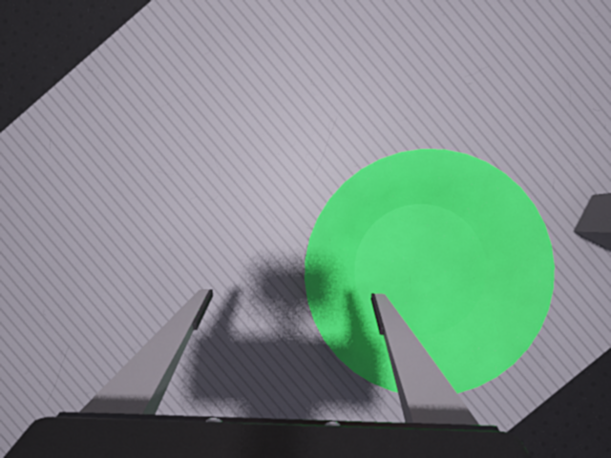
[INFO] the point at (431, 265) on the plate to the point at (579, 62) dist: 22 centimetres
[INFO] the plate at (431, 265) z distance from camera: 27.5 centimetres
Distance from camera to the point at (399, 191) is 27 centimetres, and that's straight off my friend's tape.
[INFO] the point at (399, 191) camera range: 27 centimetres
